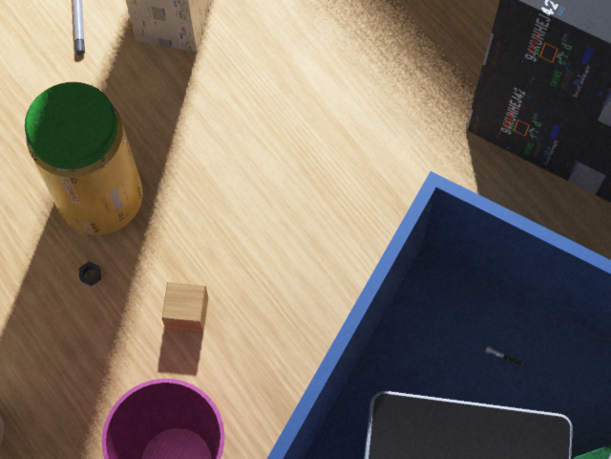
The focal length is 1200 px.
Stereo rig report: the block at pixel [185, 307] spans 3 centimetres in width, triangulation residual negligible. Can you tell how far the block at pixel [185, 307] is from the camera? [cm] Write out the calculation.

Real size = 3.0 cm, as given
Edge pixels: (163, 305), (206, 309)
Apparent size = sqrt((206 - 163)**2 + (309 - 305)**2) = 43 px
Distance from the camera = focal length * real size / apparent size = 1200 * 3.0 / 43 = 83.7 cm
